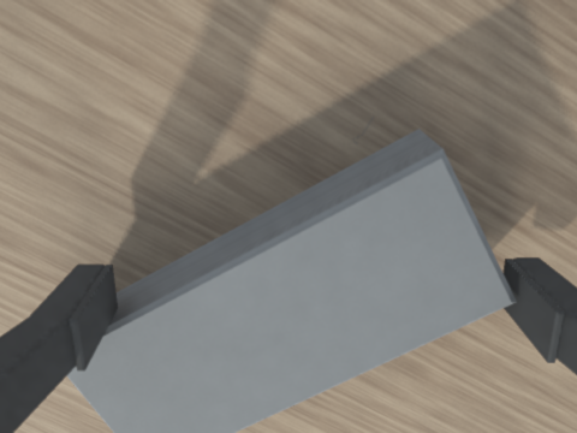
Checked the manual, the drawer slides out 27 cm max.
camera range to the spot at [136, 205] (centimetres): 16
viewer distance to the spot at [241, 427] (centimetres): 16
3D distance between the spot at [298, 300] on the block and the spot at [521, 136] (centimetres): 8
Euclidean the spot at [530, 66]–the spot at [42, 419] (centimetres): 19
